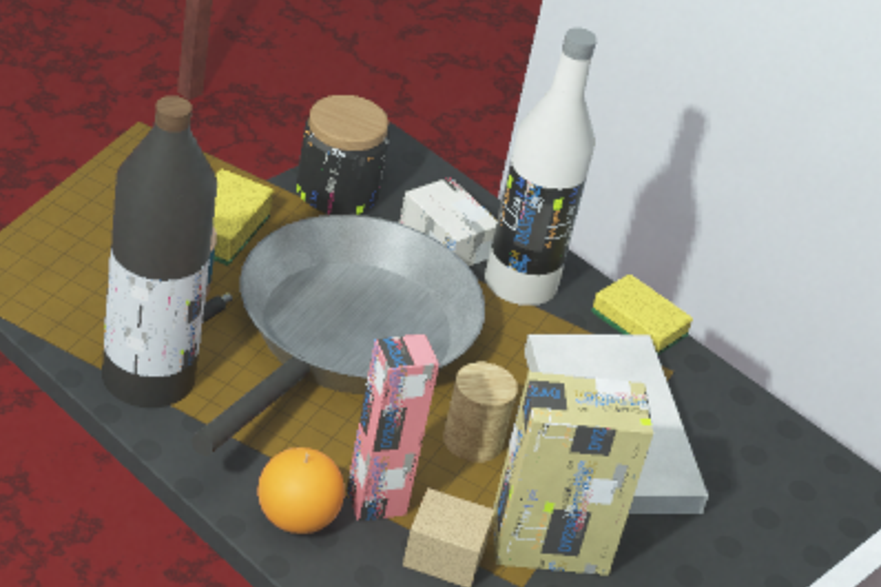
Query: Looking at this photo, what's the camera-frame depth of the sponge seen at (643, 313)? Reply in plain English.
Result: 6.5 ft.
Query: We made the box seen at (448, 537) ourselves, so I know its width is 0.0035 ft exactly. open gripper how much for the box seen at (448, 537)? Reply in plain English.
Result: Roughly 0.2 ft. The 0.0035 ft figure must have the wrong number or unit.
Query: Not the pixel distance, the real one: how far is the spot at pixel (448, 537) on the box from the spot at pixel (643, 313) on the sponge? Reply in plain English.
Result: Looks like 1.3 ft.
